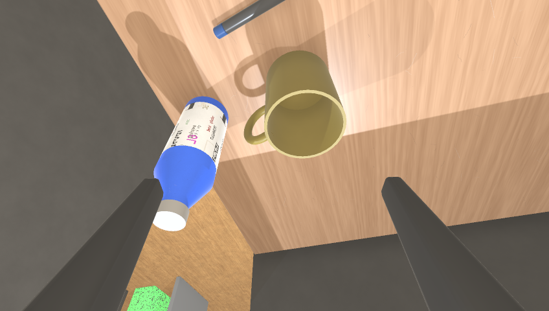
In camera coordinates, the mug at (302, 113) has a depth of 35.2 centimetres.
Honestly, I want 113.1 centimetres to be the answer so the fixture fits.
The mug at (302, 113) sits 35.2 centimetres from the camera.
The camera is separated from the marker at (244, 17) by 27.7 centimetres.
